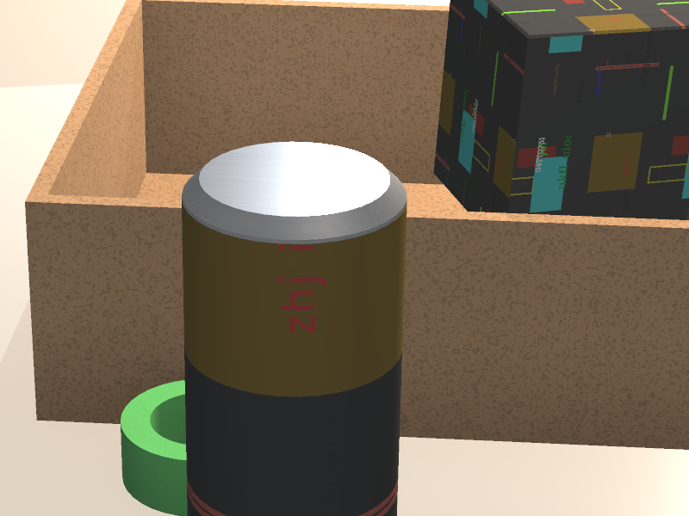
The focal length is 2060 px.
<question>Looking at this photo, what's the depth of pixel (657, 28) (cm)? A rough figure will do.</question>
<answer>64cm</answer>
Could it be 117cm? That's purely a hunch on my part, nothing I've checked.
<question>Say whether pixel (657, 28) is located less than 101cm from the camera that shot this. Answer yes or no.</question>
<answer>yes</answer>
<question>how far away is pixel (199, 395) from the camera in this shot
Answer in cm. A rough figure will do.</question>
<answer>49cm</answer>
